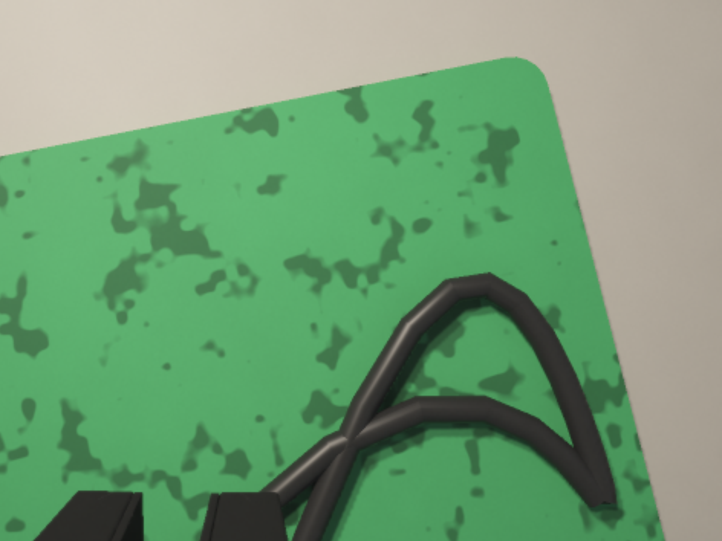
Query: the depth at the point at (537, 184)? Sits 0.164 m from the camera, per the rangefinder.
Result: 0.164 m.
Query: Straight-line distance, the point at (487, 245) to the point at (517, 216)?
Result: About 0.01 m.
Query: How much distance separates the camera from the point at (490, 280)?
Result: About 0.155 m.
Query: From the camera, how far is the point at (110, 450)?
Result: About 0.148 m.
